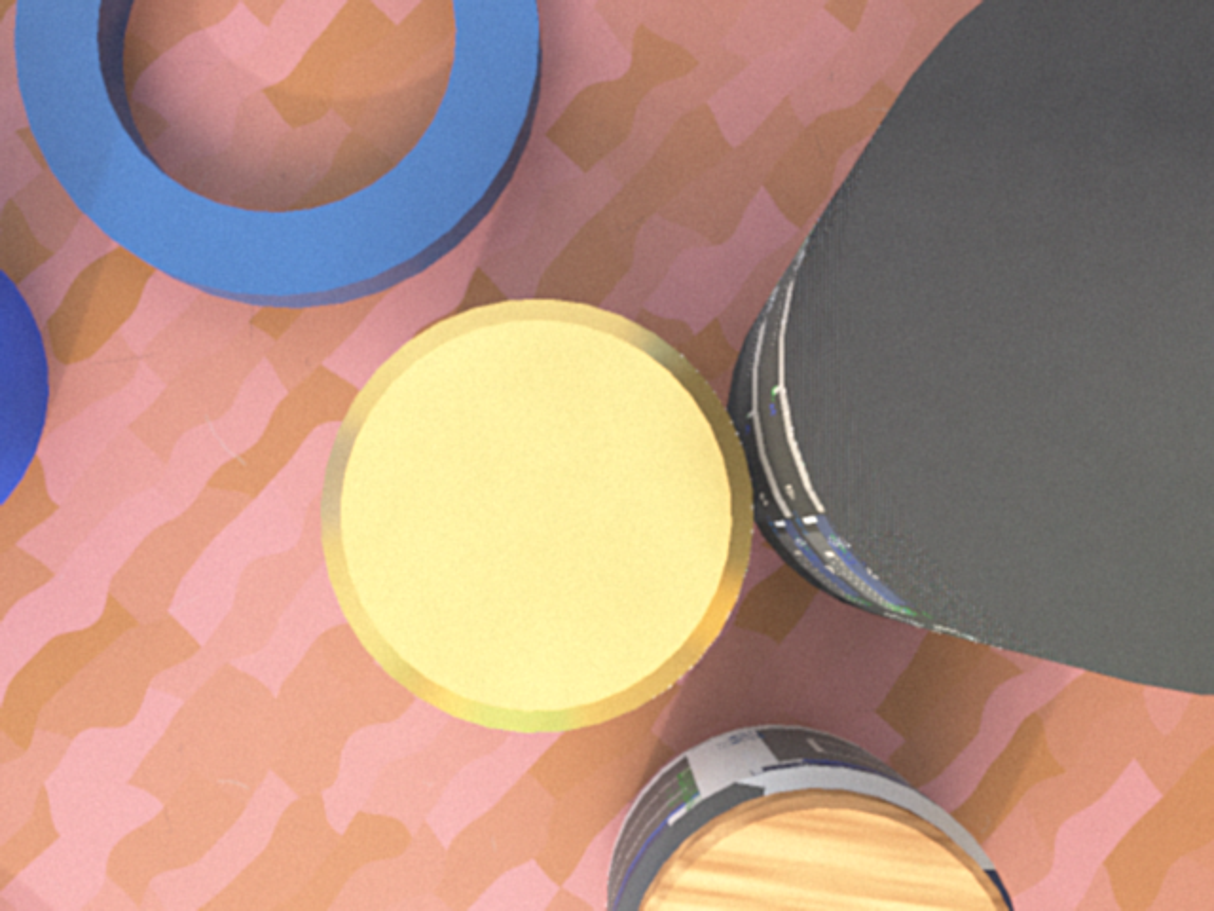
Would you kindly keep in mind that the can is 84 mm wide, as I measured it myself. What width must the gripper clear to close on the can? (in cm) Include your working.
Real size = 8.4 cm (your figure)
No estimate is needed, so the answer is 8.4 cm.
